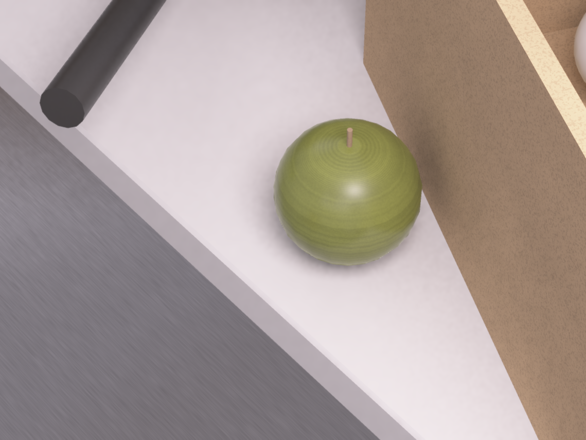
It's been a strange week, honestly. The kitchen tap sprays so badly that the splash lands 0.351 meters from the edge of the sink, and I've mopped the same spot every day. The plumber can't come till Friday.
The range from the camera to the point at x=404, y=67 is 0.72 meters.
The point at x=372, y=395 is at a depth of 0.664 meters.
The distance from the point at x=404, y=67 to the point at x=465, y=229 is 0.09 meters.
